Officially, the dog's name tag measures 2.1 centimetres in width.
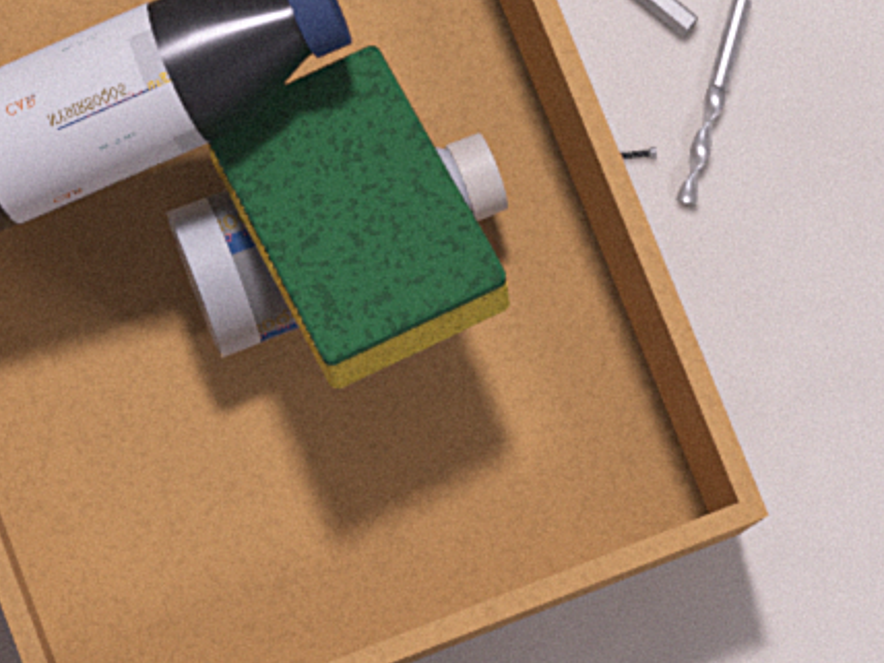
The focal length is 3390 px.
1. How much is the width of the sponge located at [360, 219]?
7.2 centimetres
